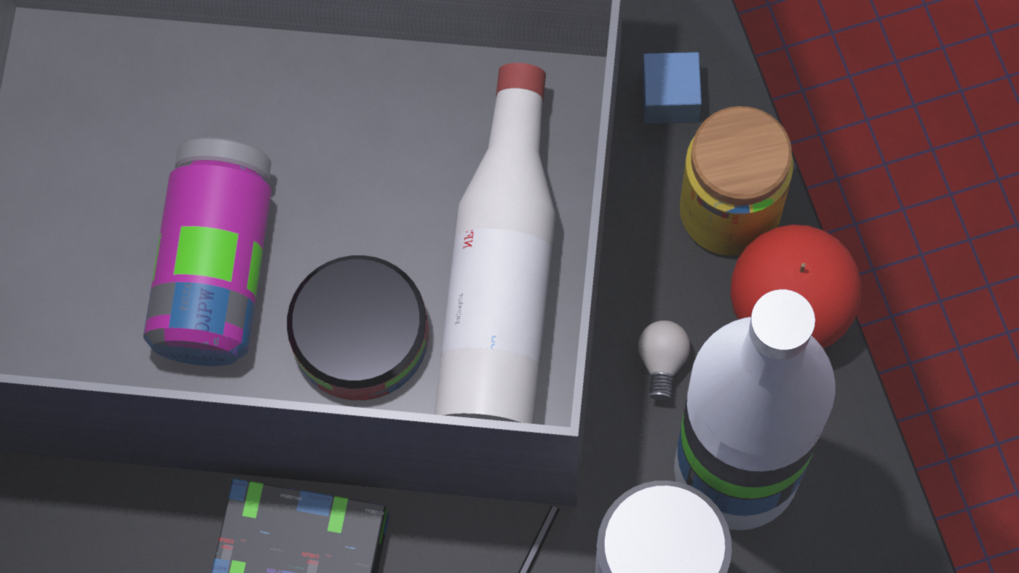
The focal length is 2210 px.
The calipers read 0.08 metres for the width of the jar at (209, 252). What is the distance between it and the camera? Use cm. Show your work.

Physical size ≈ 8.0 cm, as given
Edges: (158, 243), (260, 259)
Size in pixels = √((260 - 158)² + (259 - 243)²) = 103 px
Distance = focal length · physical size / size in pixels = 2210 · 8.0 / 103 = 171.7 cm
